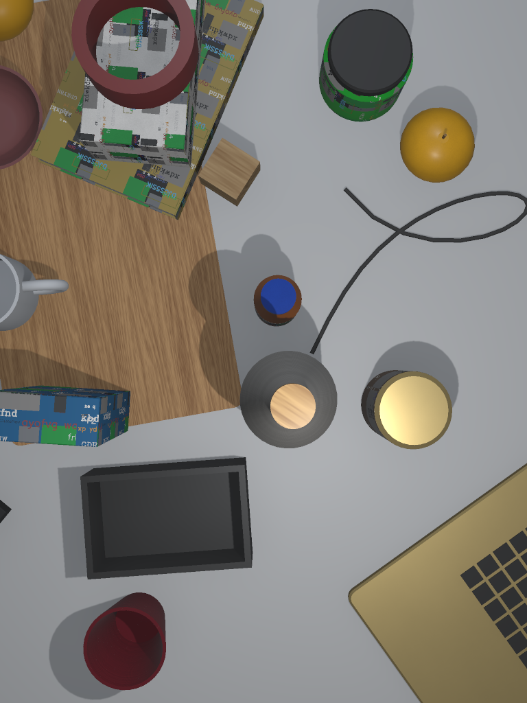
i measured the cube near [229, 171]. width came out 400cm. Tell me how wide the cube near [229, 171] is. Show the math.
400cm can't be right, so I'll go by the picture.
Distance ≈ 91.9 cm
Edges: (208, 158), (250, 185)
Size in pixels = √((250 − 208)² + (185 − 158)²) = 50 px
Focal length ≈ 990 px
Real size = distance × size in pixels ÷ focal length = 91.9 × 50 ÷ 990 = 4.6 cm
